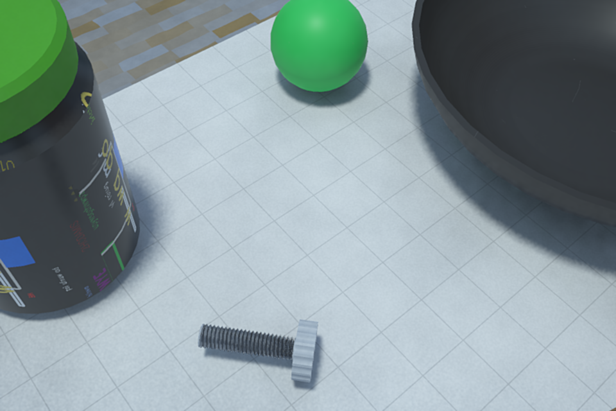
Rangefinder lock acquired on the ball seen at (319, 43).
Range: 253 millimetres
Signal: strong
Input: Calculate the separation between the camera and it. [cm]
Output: 25.3 cm.
